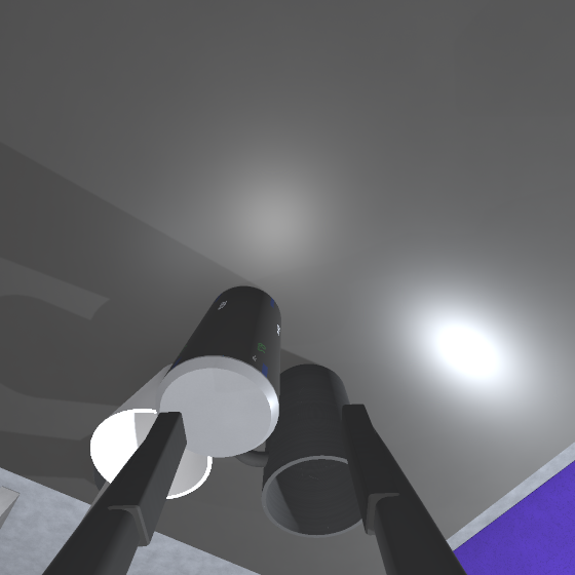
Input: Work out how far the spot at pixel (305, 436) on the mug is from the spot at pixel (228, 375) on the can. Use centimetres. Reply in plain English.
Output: Roughly 9.4 centimeters.
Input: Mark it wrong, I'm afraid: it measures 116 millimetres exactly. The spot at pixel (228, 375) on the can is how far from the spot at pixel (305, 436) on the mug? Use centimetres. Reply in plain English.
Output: Straight line: 11.6 centimeters.
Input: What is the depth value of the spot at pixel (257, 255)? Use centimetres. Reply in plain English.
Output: Depth: 29.8 centimeters.
